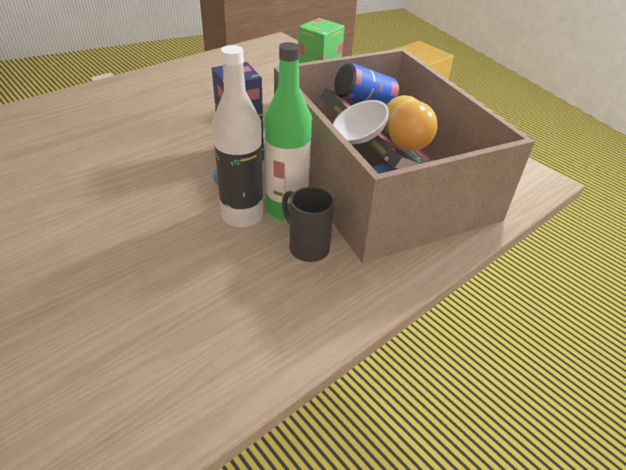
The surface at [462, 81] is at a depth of 3500 millimeters.
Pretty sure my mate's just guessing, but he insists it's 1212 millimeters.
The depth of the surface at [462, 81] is 3500 millimeters.
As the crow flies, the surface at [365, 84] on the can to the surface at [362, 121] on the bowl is 92 millimeters.
